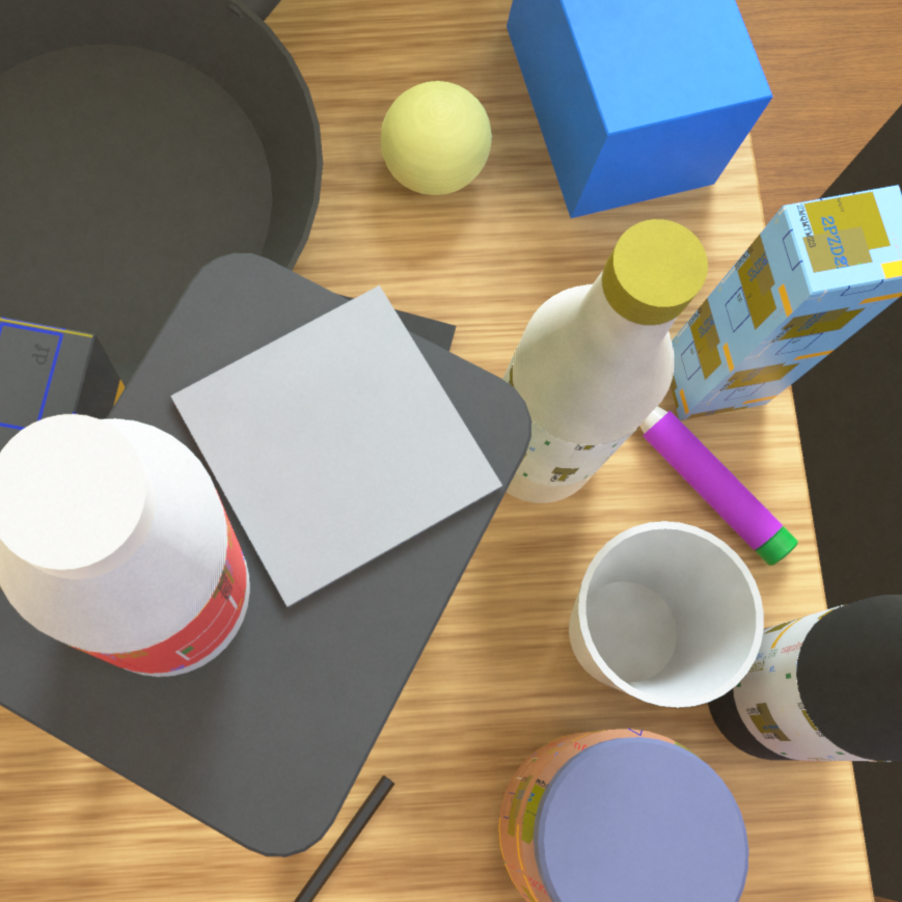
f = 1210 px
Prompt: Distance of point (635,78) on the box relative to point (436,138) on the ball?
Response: Around 97mm.

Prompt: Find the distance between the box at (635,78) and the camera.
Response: Around 559mm.

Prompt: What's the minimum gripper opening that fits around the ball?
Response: Around 55mm.

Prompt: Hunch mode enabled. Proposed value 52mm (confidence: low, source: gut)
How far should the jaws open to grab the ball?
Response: Around 55mm.

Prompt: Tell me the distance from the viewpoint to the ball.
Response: Around 591mm.

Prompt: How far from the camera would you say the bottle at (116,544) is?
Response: Around 226mm.

